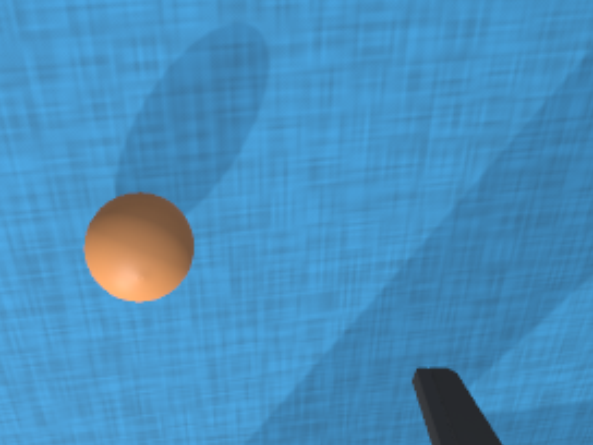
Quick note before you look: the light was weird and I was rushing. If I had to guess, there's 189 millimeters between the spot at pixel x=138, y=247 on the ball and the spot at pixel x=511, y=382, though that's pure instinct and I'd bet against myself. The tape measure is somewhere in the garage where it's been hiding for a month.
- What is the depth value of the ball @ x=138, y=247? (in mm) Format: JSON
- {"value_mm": 198}
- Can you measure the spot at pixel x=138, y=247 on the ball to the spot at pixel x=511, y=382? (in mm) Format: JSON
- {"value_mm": 223}
